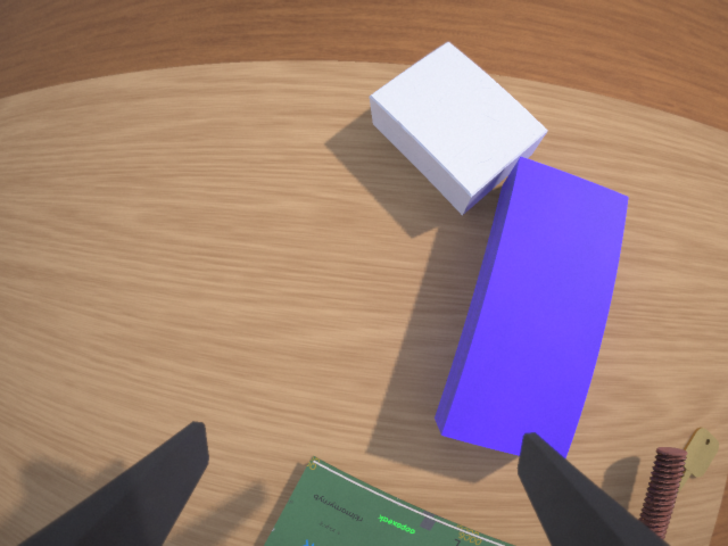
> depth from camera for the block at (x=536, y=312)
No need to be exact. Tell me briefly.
Looks like 17 cm.
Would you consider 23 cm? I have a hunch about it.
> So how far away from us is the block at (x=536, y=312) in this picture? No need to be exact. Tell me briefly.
Looks like 17 cm.
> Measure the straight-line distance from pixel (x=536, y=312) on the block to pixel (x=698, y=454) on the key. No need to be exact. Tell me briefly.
They're about 17 cm apart.
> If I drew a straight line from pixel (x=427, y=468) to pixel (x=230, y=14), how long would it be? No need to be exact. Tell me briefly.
Approximately 155 cm.
